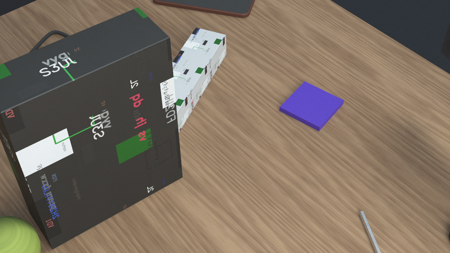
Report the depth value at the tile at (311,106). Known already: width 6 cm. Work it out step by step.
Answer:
Actual size ≈ 6.0 cm (as stated)
Edge pixels: (291, 95), (332, 116)
Apparent size = √((332 - 291)² + (116 - 95)²) = 46 px
Focal length ≈ 640 px
Depth = focal length · actual size / apparent size = 640 · 6.0 / 46 = 83.5 cm
